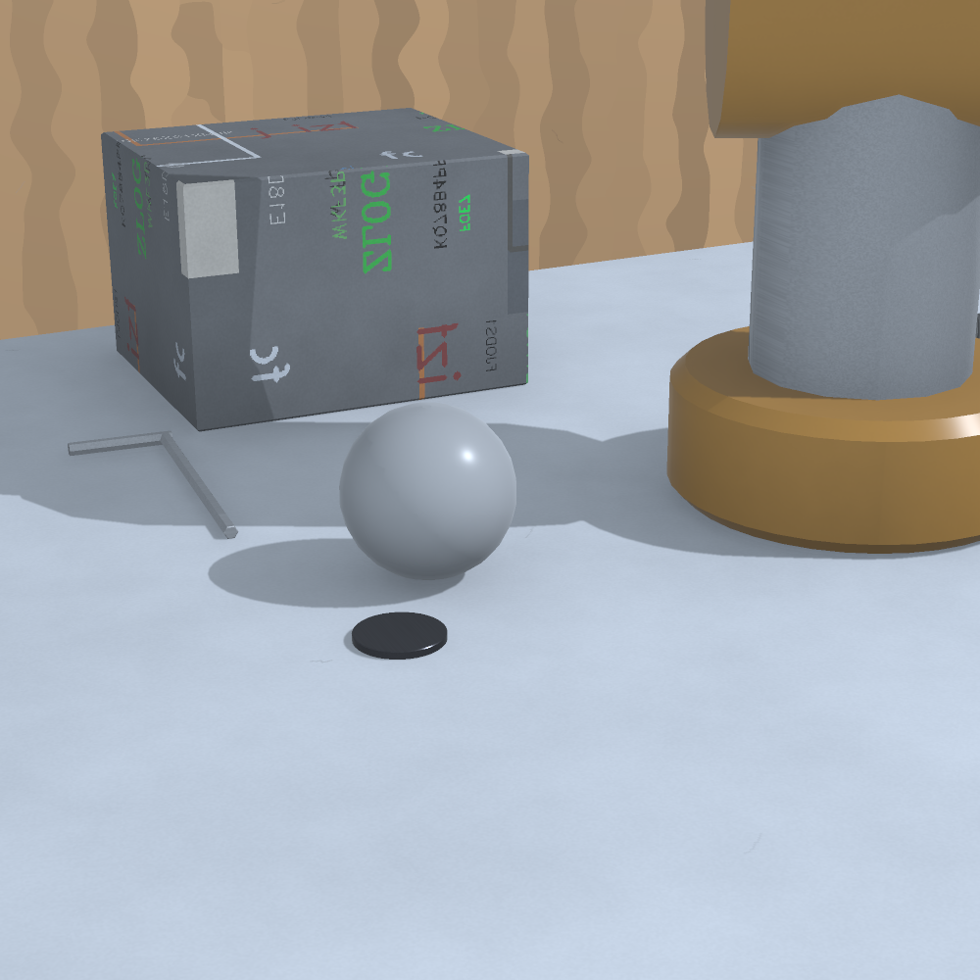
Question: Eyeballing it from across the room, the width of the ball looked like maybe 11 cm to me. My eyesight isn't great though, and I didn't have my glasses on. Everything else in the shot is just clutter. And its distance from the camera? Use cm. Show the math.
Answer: Real size ≈ 4.2 cm
Opposite edges: (339, 490), (515, 490)
Size in pixels = 515 − 339 = 176 px
Focal length ≈ 1950 px
Distance from the camera = focal length × real size / size in pixels = 1950 × 4.2 / 176 = 46.5 cm
